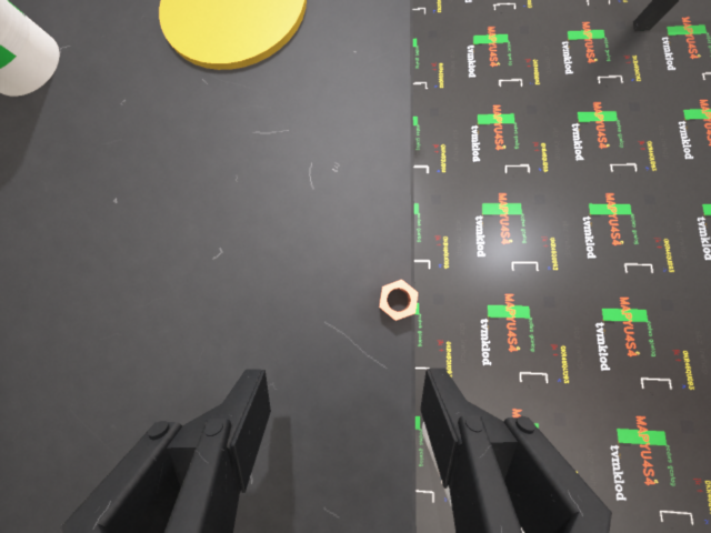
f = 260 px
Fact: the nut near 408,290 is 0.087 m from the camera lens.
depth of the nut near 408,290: 0.087 m
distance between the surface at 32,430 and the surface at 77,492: 0.029 m
